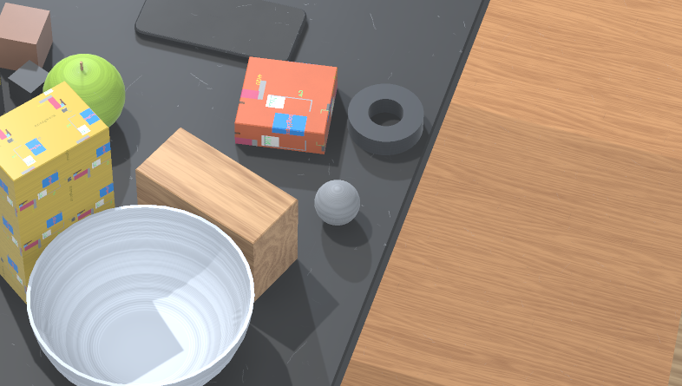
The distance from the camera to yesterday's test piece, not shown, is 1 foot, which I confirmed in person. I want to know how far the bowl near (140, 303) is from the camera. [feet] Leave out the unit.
8
